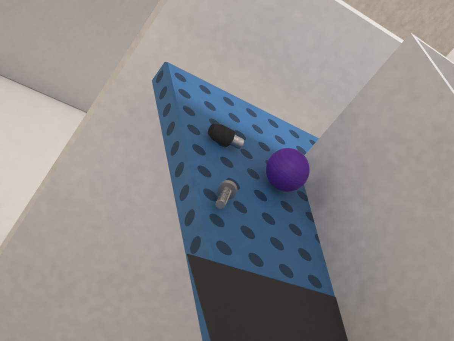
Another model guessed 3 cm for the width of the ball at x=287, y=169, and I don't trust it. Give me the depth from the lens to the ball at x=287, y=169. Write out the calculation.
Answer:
Actual span ~ 3.9 cm
Edges: (272, 154), (303, 185)
Span in the image = sqrt((303 - 272)**2 + (185 - 154)**2) = 44 px
Focal length ~ 700 px
Depth = focal length * actual span / span in the image = 700 * 3.9 / 44 = 62.0 cm
